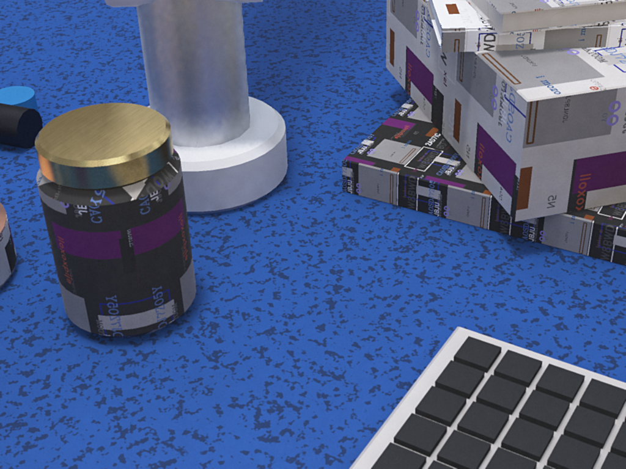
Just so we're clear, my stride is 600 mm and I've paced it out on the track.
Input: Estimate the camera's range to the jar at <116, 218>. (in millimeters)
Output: Approx. 421 mm.
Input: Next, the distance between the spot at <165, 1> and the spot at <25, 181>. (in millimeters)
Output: Approx. 164 mm.
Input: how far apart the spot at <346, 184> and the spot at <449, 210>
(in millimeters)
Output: Approx. 67 mm.
